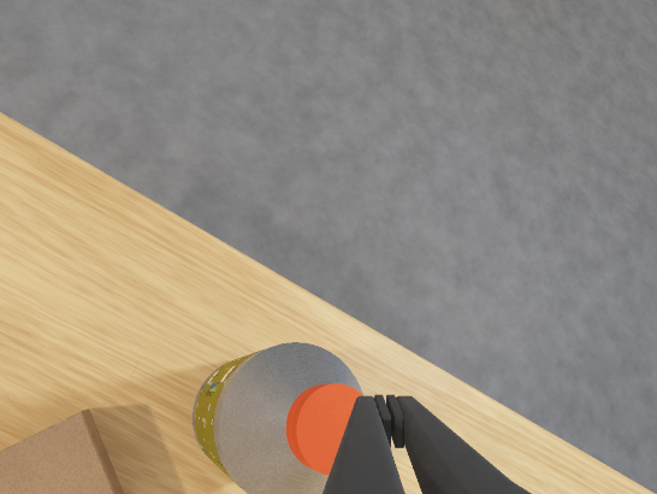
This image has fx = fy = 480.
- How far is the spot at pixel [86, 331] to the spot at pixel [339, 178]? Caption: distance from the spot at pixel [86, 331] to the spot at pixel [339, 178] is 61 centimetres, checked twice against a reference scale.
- 61 centimetres
